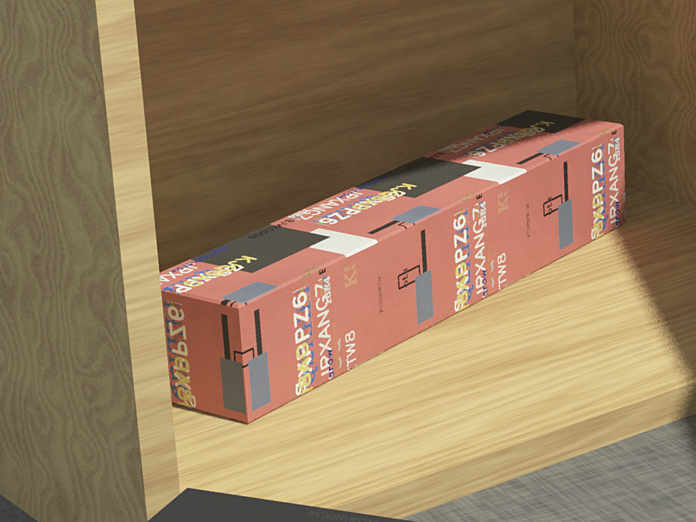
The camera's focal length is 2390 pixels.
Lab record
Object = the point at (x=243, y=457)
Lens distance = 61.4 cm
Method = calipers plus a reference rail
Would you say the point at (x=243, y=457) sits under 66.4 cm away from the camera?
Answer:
yes
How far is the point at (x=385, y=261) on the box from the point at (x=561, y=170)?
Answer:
8.8 cm
